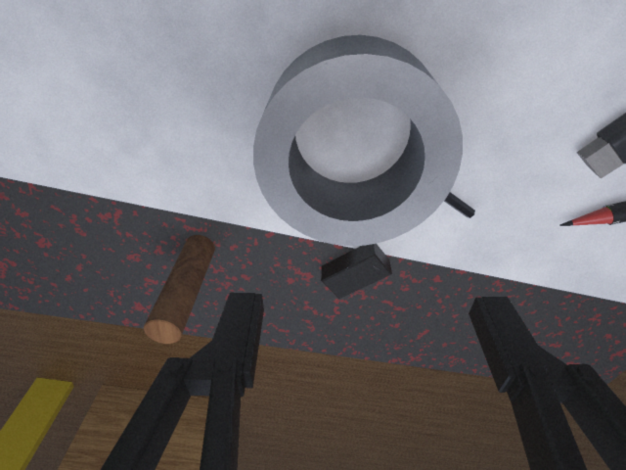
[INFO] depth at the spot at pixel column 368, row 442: 206.5 cm
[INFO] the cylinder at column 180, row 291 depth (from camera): 25.7 cm
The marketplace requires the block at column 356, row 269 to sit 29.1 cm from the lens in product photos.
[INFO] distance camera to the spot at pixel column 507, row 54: 21.4 cm
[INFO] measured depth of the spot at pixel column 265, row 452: 220.7 cm
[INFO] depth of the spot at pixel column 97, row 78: 23.2 cm
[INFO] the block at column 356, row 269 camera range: 29.4 cm
